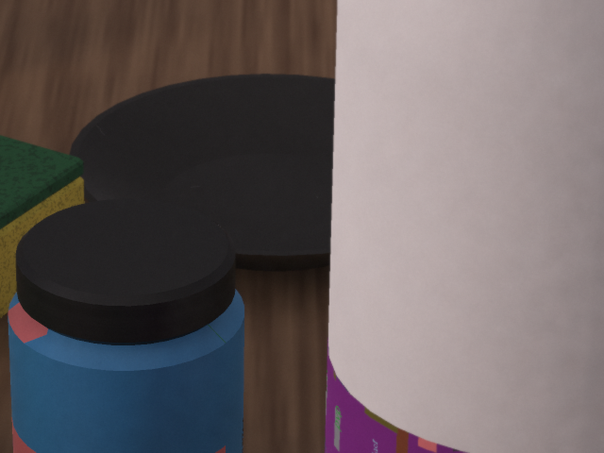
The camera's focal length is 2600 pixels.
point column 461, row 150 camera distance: 48.5cm
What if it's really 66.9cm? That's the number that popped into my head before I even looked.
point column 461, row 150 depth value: 48.5cm
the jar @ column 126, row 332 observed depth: 67.8cm
